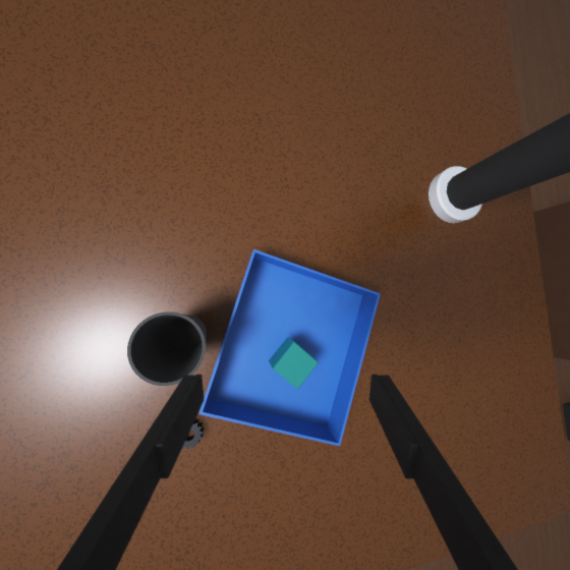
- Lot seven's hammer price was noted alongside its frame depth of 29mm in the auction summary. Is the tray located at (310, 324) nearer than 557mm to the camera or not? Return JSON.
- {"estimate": true}
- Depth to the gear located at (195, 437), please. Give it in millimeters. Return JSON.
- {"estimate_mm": 319}
